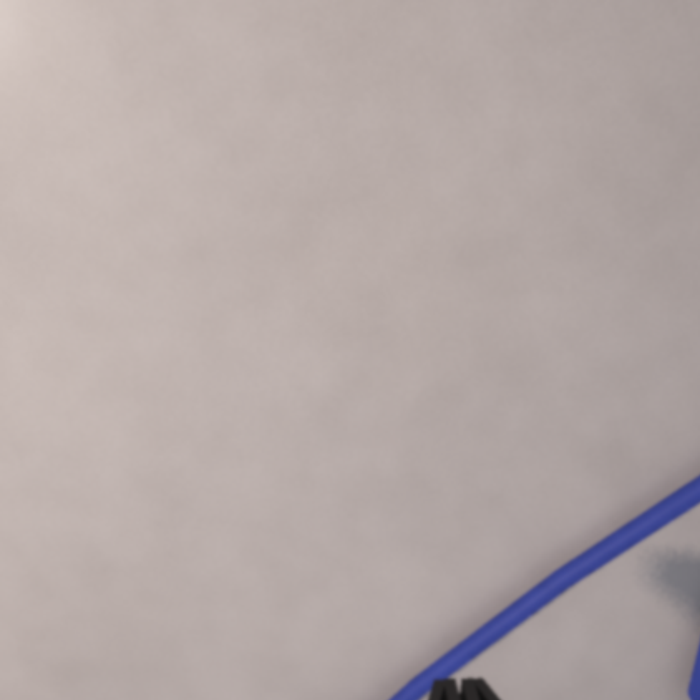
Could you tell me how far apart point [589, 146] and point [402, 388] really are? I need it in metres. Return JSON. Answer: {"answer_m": 0.063}
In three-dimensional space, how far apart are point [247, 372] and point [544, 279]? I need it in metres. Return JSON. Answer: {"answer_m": 0.066}
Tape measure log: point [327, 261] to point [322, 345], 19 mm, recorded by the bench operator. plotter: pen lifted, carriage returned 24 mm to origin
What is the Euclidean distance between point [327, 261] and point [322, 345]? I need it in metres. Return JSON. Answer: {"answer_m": 0.019}
